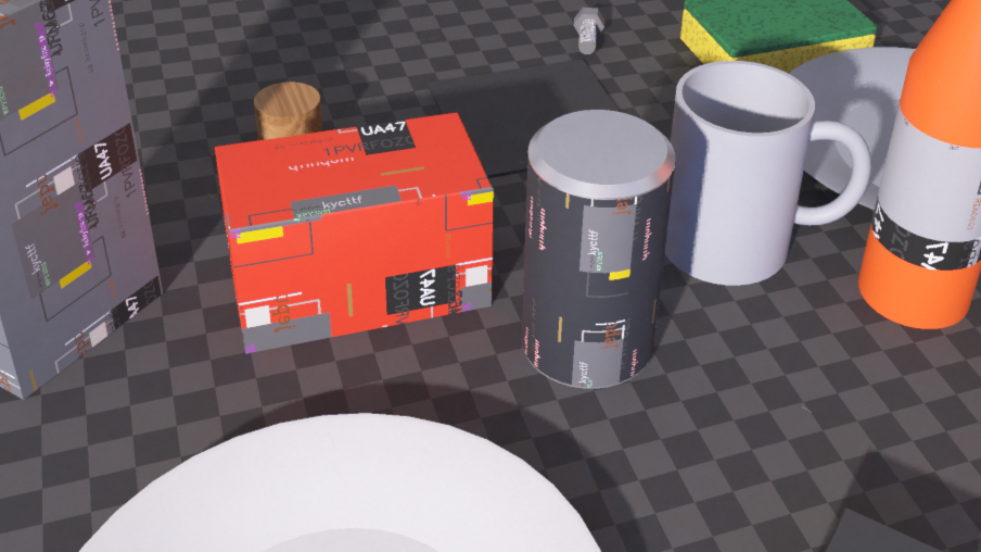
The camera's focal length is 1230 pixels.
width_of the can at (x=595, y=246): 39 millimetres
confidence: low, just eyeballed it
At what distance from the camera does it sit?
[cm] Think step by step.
Physical size ≈ 6.2 cm
Edge pixels: (526, 241), (663, 256)
Size in pixels = sqrt((663 - 526)^2 + (256 - 241)^2) = 138 px
Distance from the camera = focal length * physical size / size in pixels = 1230 * 6.2 / 138 = 55.3 cm
